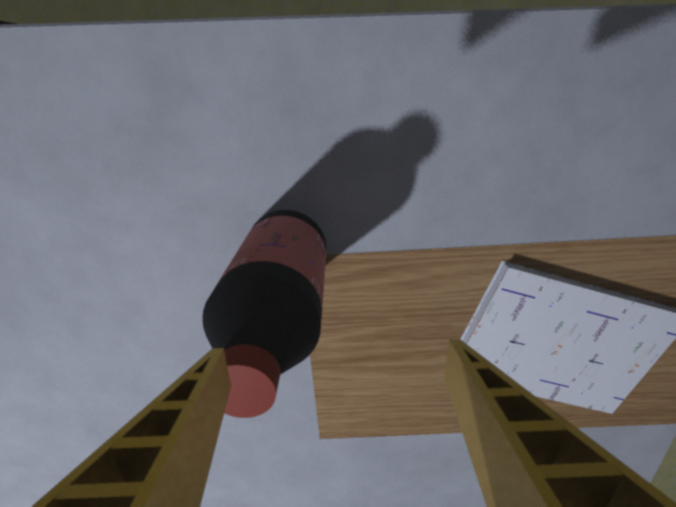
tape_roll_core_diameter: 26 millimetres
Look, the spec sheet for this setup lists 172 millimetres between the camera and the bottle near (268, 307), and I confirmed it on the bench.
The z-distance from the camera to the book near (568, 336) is 312 millimetres.
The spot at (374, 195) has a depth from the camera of 274 millimetres.
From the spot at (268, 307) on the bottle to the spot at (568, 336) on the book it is 278 millimetres.
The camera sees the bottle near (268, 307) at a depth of 172 millimetres.
